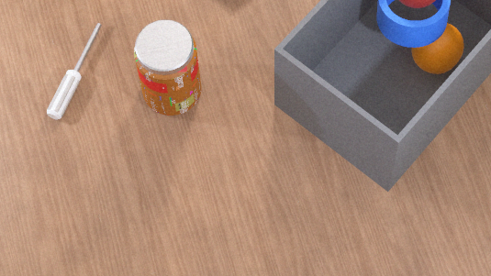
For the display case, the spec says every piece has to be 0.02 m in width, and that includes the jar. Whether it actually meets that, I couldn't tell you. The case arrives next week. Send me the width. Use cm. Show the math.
Distance from the camera: about 169.3 cm
Edge pixels: (138, 71), (197, 63)
Span in the image = sqrt((197 - 138)^2 + (71 - 63)^2) = 60 px
Focal length: about 1300 px
Real span = distance from the camera * span in the image / focal length = 169.3 * 60 / 1300 = 7.8 cm
